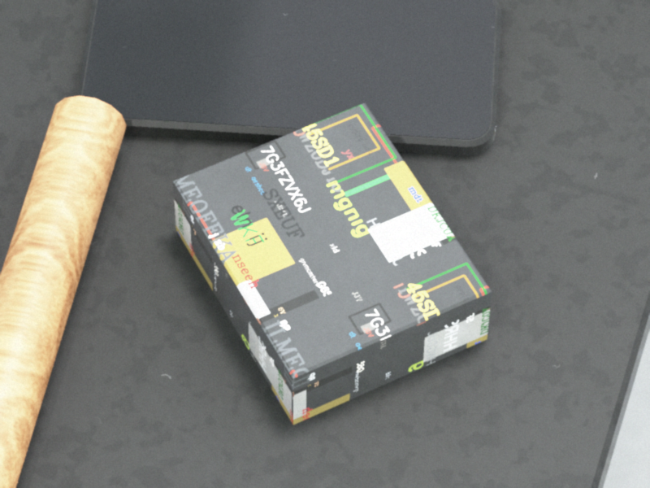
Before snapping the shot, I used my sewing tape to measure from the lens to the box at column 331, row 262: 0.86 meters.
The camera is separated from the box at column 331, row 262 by 0.86 meters.
